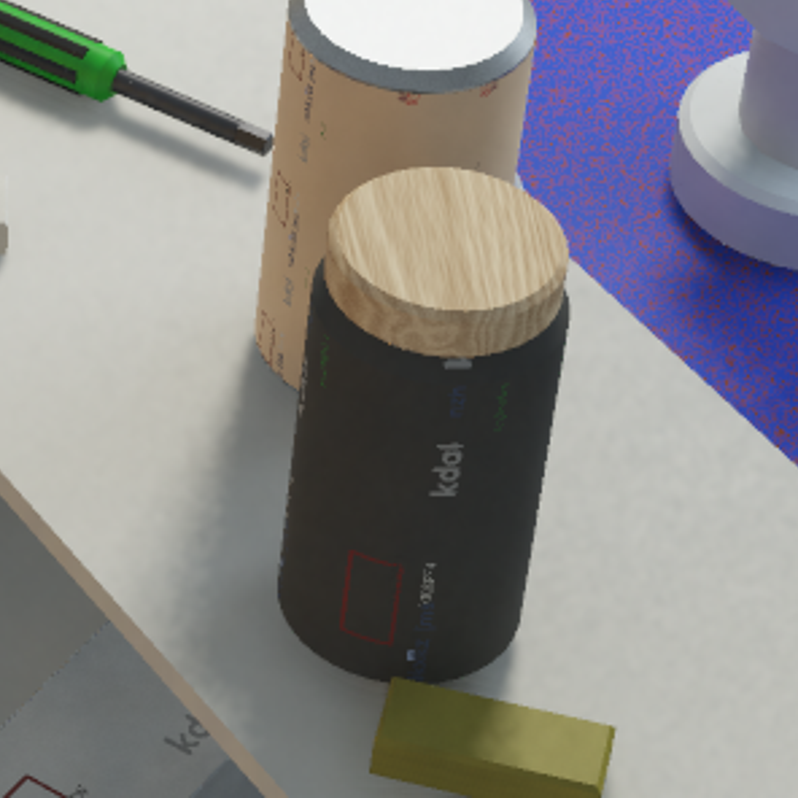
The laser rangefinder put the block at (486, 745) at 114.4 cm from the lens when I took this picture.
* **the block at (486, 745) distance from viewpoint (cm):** 114.4
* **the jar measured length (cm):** 14.2
